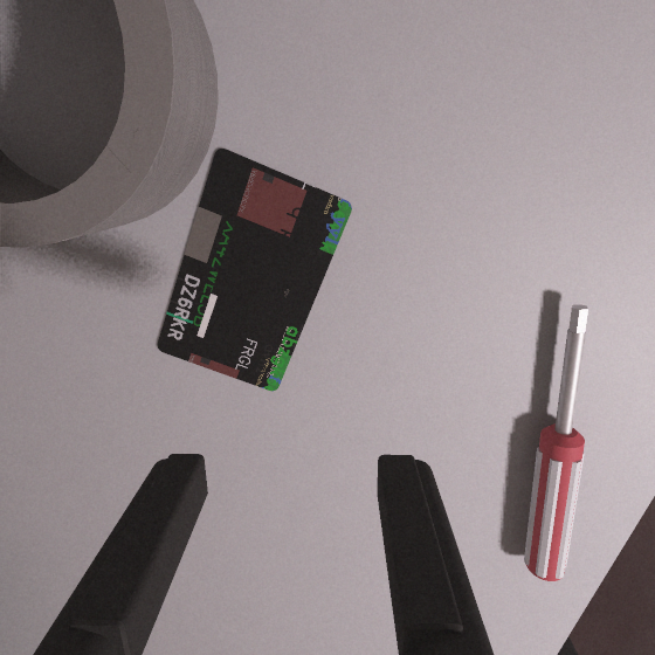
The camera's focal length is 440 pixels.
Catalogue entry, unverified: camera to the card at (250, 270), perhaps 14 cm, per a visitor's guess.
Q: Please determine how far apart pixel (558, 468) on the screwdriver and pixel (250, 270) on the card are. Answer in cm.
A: Straight-line distance, pixel (558, 468) on the screwdriver to pixel (250, 270) on the card: 15.2 cm.
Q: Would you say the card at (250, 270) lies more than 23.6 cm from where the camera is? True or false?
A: False.
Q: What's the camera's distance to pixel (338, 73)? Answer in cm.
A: The depth of pixel (338, 73) is 15.3 cm.
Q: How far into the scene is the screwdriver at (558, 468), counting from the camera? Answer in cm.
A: Relative to the camera, the screwdriver at (558, 468) sits at a depth of 18.7 cm.
